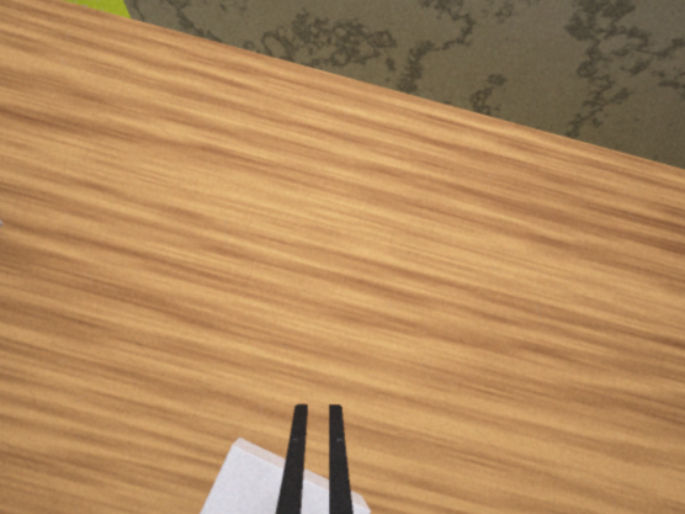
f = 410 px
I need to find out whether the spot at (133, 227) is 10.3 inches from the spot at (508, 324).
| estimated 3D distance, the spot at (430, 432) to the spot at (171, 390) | 6.2 inches. |
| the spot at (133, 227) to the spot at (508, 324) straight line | 10.2 inches. |
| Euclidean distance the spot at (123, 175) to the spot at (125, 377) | 5.3 inches. |
